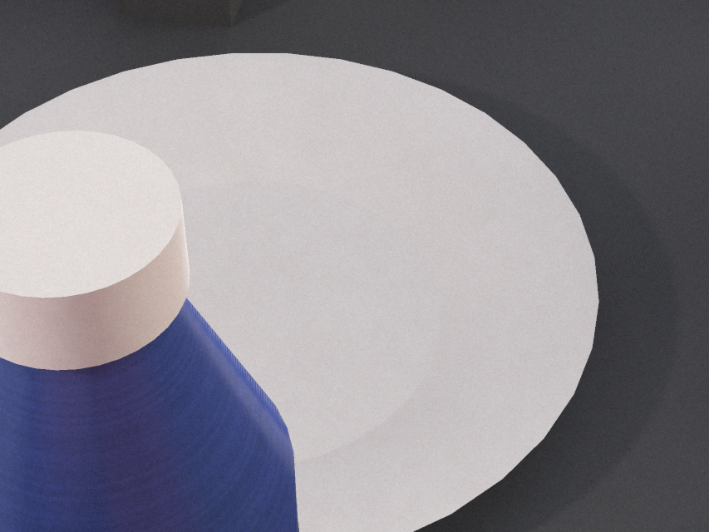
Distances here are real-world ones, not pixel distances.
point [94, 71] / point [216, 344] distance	27.9 centimeters.
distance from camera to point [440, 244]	46.9 centimeters.
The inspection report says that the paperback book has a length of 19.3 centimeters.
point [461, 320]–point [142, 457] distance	21 centimeters.
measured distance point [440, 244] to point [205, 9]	11.5 centimeters.
